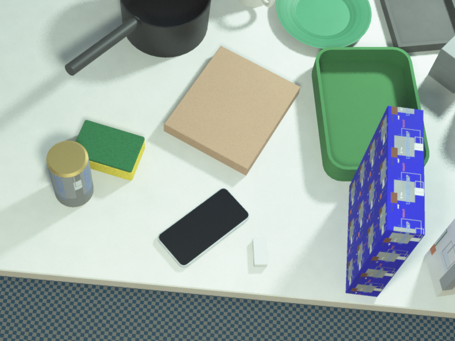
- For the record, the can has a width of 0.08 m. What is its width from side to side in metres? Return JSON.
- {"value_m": 0.08}
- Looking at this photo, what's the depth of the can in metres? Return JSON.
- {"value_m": 1.57}
